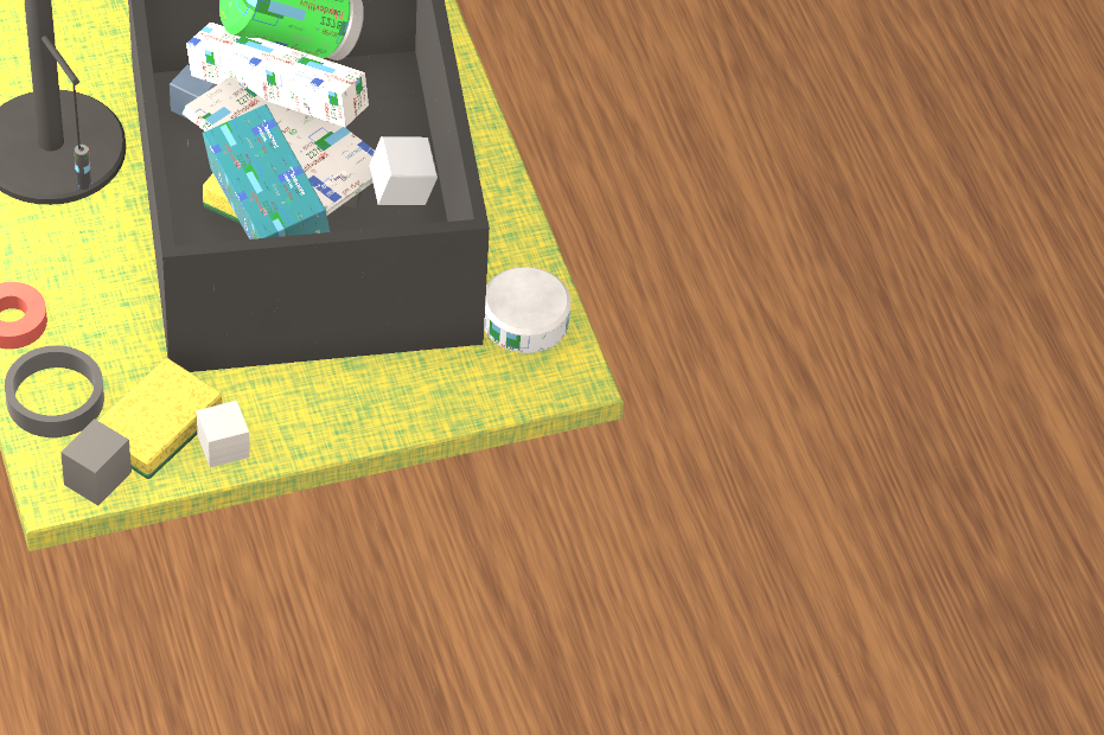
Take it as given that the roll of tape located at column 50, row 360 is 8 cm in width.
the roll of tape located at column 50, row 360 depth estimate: 273 cm
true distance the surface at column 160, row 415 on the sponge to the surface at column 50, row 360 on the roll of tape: 11 cm
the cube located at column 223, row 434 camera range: 266 cm
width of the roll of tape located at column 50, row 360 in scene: 8 cm
